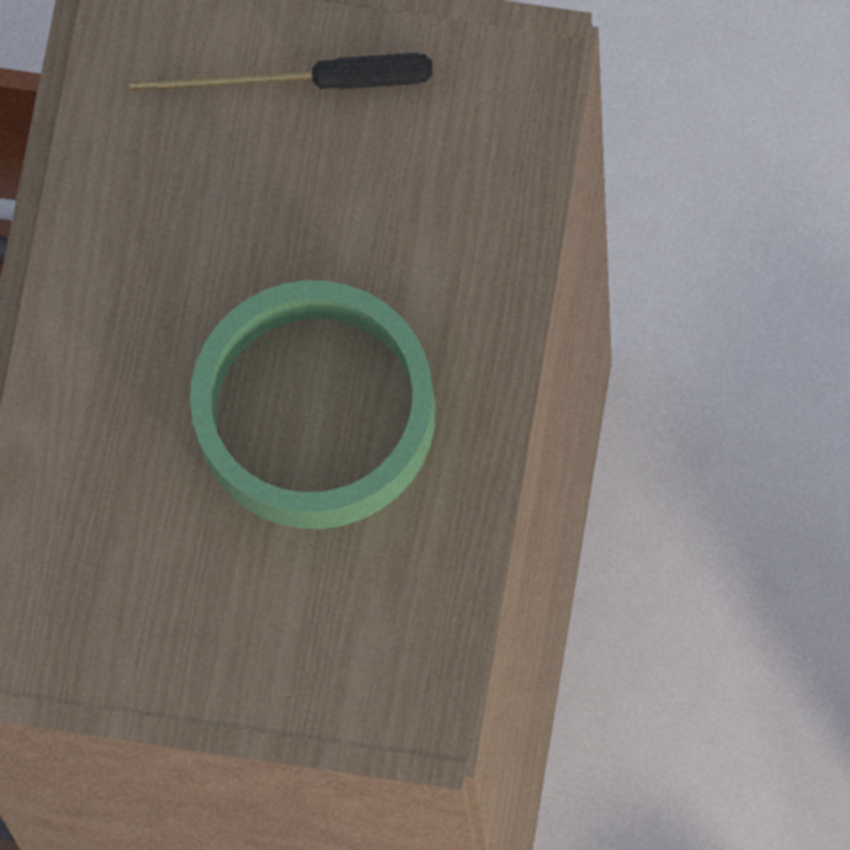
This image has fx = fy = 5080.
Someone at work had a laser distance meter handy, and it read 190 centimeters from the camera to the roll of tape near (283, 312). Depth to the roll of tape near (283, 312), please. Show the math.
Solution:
Depth ≈ 190.0 cm (your figure)
No estimate is needed, so the answer is 190.0 cm.
